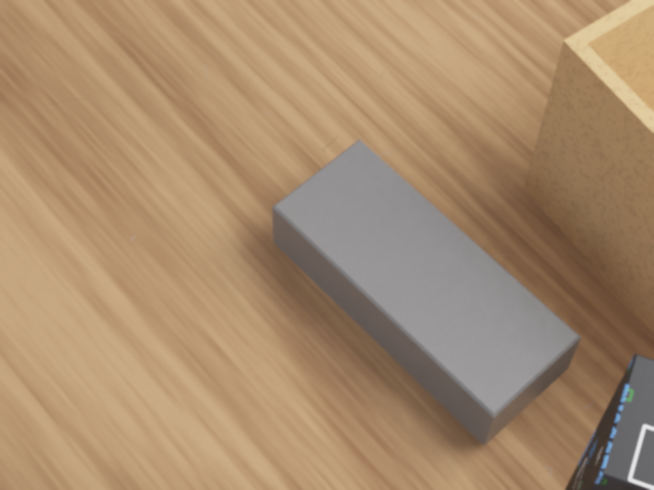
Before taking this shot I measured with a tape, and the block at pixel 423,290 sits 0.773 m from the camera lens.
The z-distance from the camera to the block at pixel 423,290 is 0.773 m.
